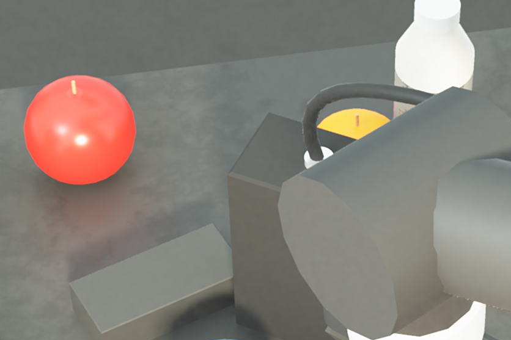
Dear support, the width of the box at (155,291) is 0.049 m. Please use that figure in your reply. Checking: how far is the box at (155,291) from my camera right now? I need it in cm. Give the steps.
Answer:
Real size ≈ 4.9 cm (from the question)
Edge pixels: (141, 252), (174, 329)
Apparent size = √((174 - 141)² + (329 - 252)²) = 84 px
Focal length ≈ 1820 px
Depth = focal length × real size / apparent size = 1820 × 4.9 / 84 = 106.2 cm
